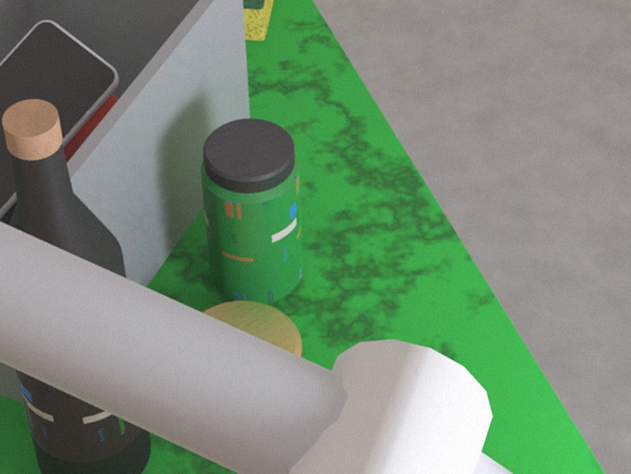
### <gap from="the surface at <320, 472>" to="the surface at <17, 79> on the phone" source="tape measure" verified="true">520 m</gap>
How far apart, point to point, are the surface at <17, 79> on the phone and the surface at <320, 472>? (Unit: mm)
520 m can't be right. It looks like about 520 millimeters.

